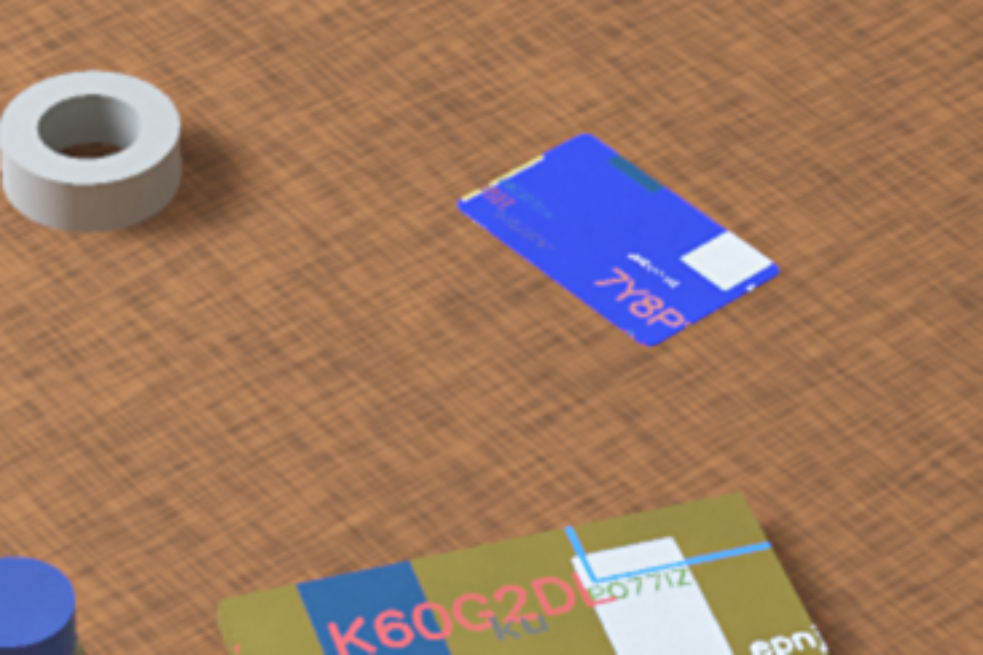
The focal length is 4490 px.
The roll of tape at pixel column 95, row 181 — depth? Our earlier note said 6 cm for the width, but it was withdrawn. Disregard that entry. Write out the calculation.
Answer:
True size ≈ 5.3 cm
Edges: (1, 153), (178, 153)
Size in pixels = 178 - 1 = 177 px
Distance from the camera = focal length × true size / size in pixels = 4490 × 5.3 / 177 = 134.4 cm
